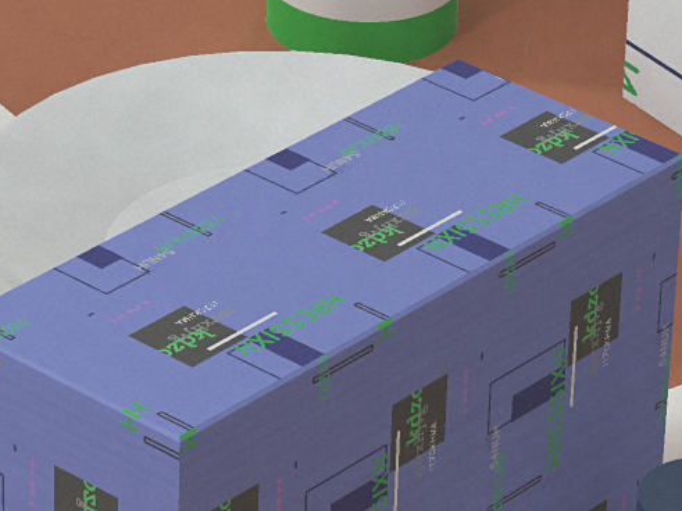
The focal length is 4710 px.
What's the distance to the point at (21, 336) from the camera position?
905mm.

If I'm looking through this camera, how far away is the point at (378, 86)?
1362mm.

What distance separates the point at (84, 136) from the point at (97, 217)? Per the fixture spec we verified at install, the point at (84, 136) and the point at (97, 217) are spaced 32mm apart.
32mm.

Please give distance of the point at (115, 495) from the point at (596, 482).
139mm.

